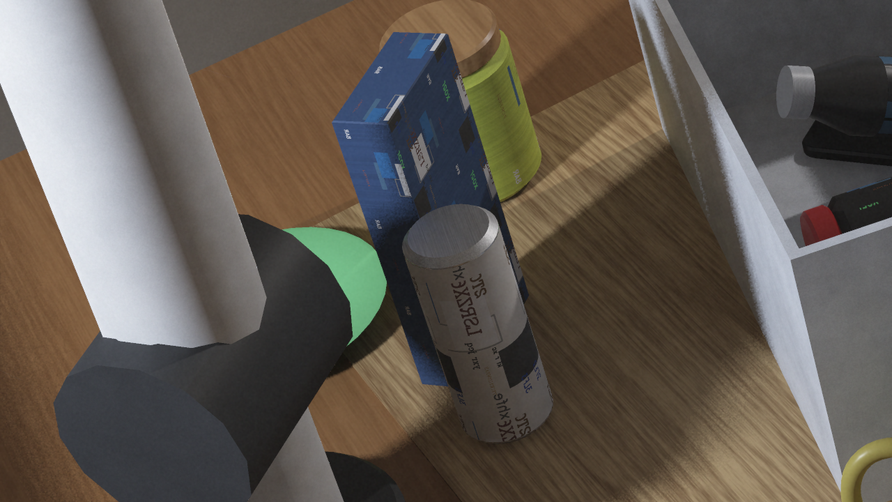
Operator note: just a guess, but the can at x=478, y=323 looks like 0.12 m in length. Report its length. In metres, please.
0.14 m
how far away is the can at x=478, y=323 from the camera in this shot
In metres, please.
1.58 m
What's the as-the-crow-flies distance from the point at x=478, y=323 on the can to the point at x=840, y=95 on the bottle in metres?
0.26 m
